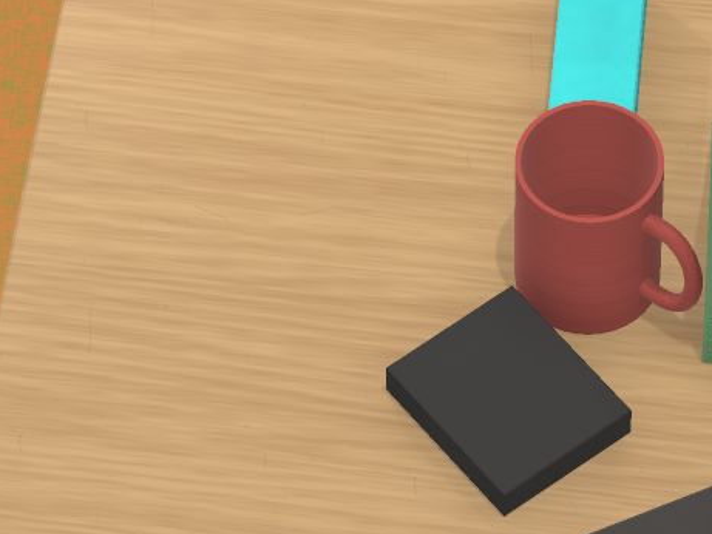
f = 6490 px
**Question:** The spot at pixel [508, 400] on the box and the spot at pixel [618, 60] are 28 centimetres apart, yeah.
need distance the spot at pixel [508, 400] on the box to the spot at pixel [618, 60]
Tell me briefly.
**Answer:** It comes to 28 centimetres.

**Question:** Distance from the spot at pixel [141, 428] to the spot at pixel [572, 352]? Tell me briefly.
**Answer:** I get 30 centimetres.

